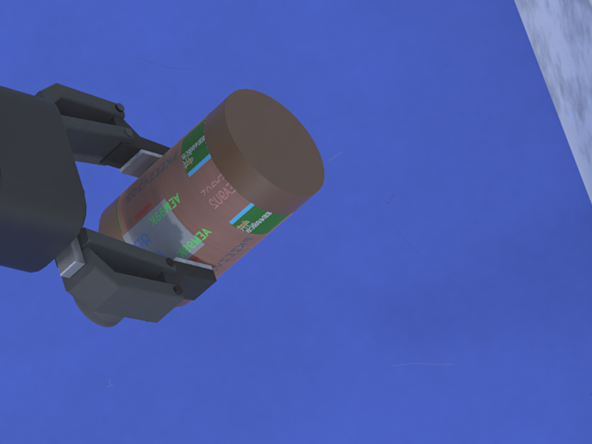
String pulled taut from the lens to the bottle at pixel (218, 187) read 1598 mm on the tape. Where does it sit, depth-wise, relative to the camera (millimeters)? 1598
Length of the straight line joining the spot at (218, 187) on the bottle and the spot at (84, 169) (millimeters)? 316
